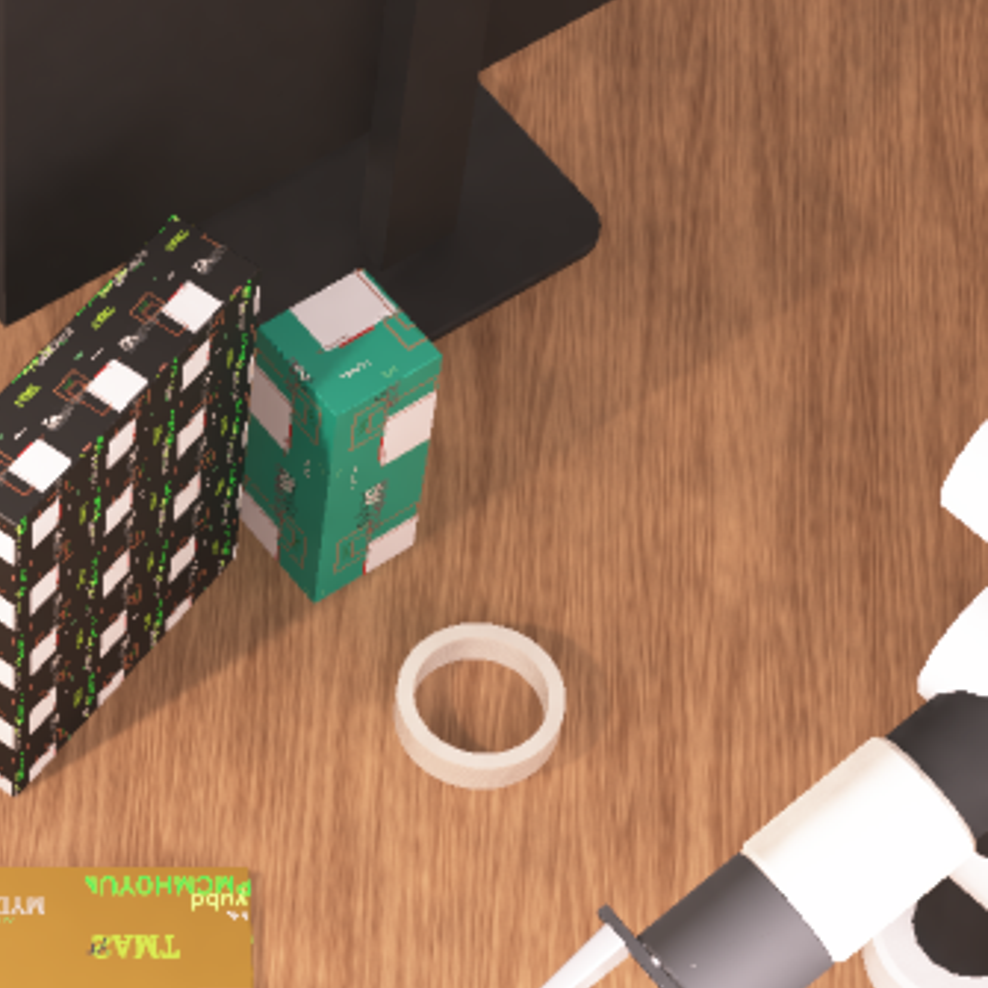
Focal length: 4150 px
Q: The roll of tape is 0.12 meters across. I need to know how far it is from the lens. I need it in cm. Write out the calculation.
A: Physical span ≈ 12.0 cm (as stated)
Edge pixels: (399, 690), (558, 722)
Span in the image = √((558 − 399)² + (722 − 690)²) = 162 px
Distance = focal length × physical span ÷ span in the image = 4150 × 12.0 ÷ 162 = 307.4 cm
